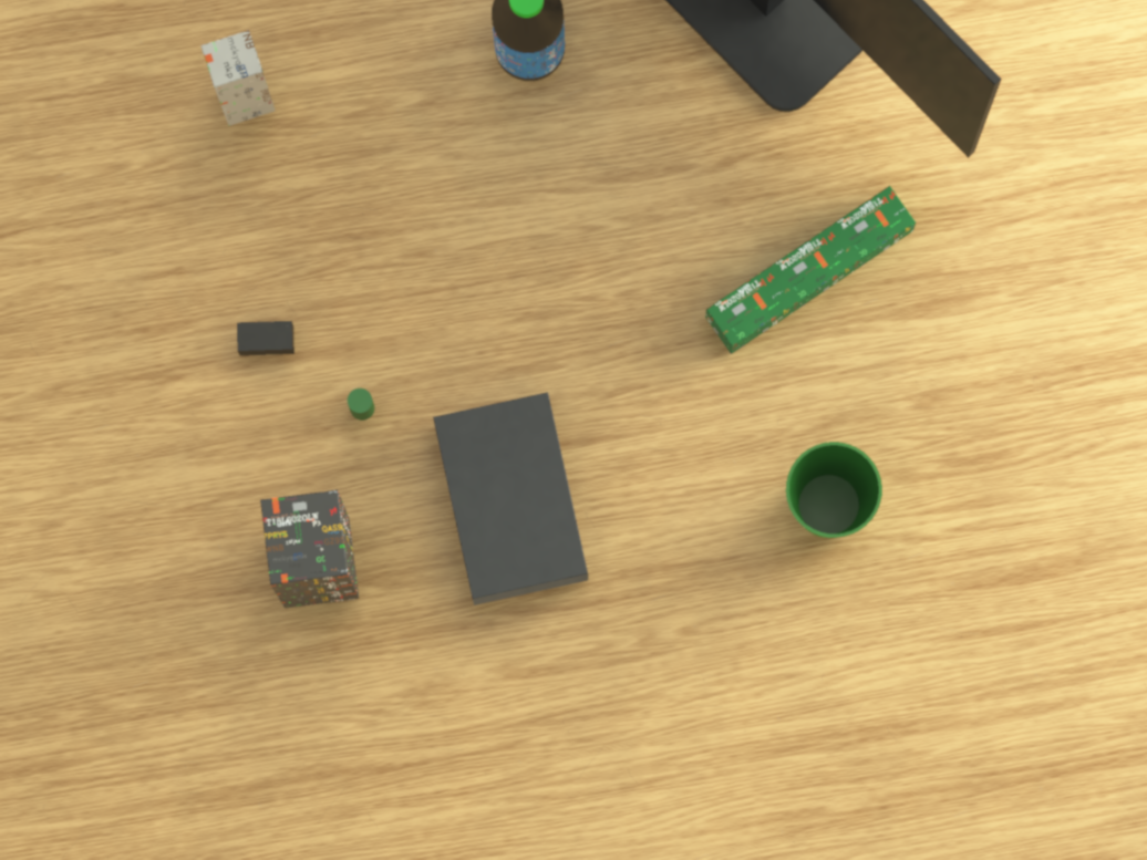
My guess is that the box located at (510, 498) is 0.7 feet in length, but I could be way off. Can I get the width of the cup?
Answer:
It measures about 0.3 feet.
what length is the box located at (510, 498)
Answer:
It measures roughly 0.6 feet.
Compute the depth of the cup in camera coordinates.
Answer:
Depth: 15 feet.
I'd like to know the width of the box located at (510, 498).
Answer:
Just about 0.3 feet.
